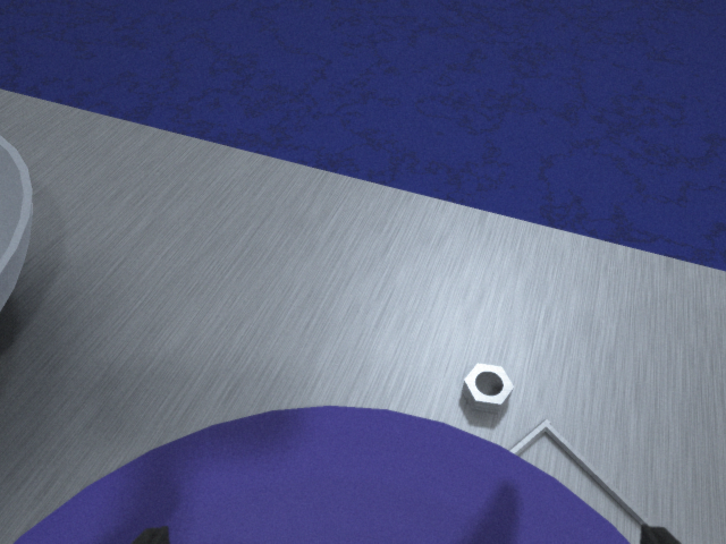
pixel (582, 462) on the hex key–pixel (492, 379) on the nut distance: 43 mm
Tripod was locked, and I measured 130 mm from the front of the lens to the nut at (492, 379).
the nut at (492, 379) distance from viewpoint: 130 mm
